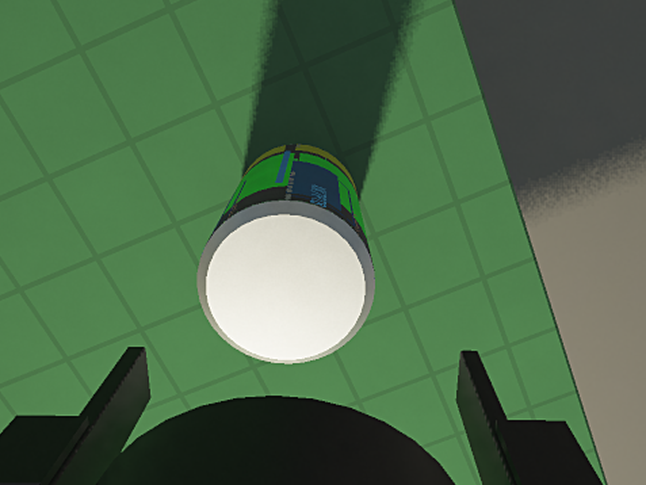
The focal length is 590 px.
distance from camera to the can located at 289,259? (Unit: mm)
212
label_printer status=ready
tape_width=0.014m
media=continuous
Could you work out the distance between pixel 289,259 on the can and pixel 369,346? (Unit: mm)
166
